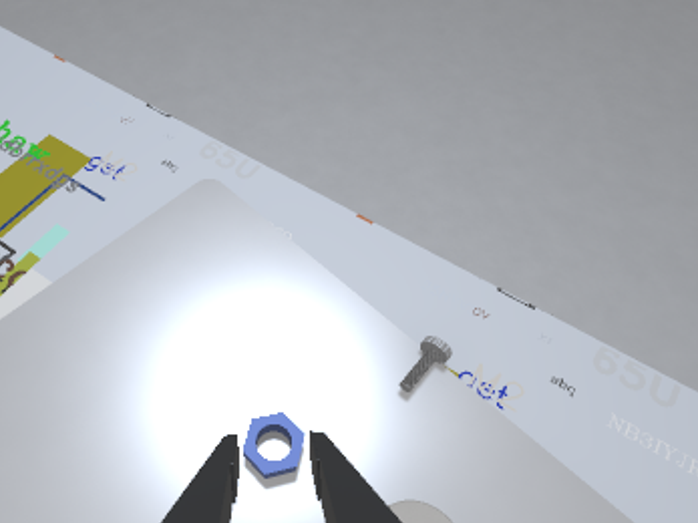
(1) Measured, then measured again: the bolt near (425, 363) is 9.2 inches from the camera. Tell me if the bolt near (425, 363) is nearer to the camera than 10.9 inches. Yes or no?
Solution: Yes.
